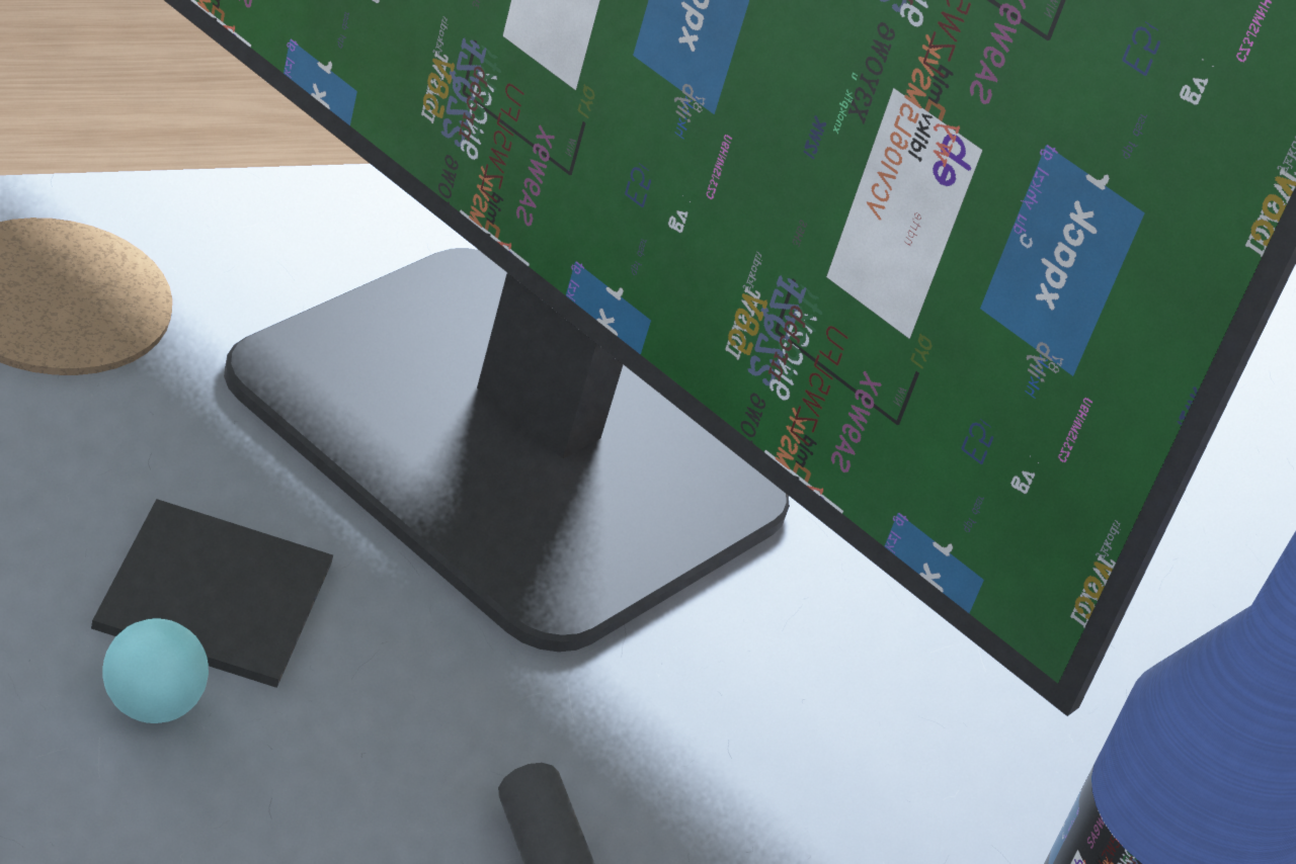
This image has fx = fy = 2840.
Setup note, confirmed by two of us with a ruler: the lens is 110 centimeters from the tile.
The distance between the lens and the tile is 110 centimeters.
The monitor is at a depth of 105.7 centimeters.
